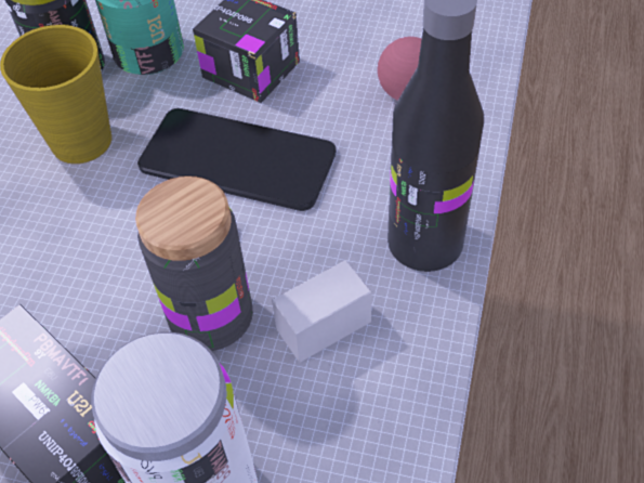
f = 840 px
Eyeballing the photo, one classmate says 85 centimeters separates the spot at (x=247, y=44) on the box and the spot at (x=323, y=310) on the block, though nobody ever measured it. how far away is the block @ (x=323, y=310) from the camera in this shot 57.9 centimeters
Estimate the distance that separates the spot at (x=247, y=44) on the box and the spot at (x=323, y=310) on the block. 26.5 centimeters
